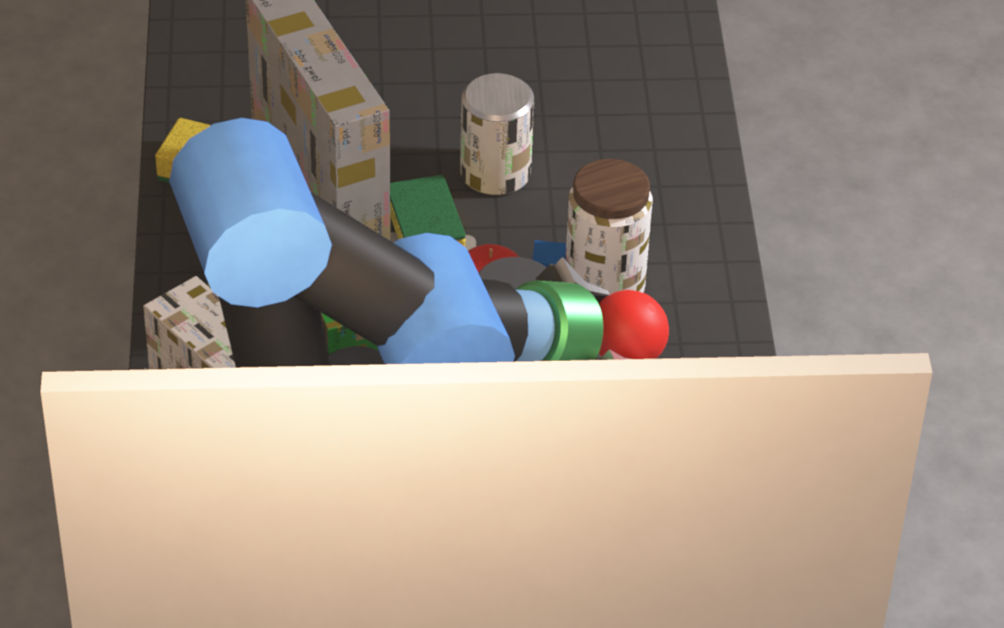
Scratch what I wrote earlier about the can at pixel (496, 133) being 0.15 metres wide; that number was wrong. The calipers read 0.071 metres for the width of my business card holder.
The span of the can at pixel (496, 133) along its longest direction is 0.13 metres.
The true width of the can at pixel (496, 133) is 0.07 metres.
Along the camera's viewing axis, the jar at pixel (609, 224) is 2.74 metres out.
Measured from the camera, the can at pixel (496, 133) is 2.88 metres away.
